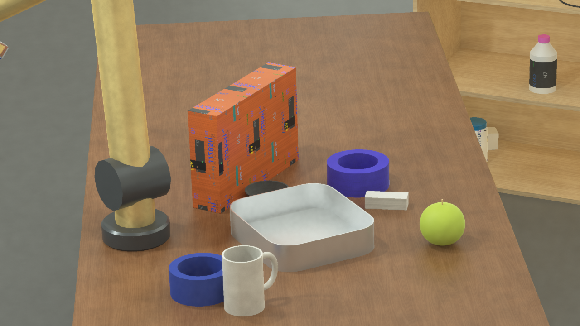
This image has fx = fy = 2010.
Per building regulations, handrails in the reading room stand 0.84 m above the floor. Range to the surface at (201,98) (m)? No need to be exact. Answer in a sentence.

It's 4.2 m away.

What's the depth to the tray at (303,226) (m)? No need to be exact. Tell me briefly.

Roughly 3.6 m.

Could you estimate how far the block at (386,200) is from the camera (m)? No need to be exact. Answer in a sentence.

It's about 3.6 m away.

